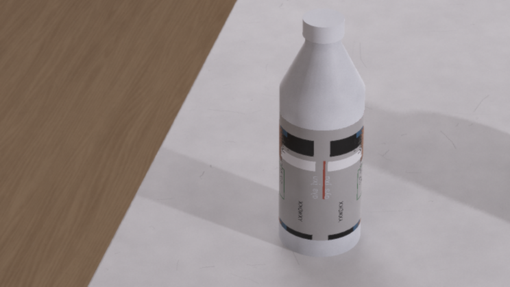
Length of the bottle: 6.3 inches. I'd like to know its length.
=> The true length of the bottle, not its pixel size, is 6.3 inches.
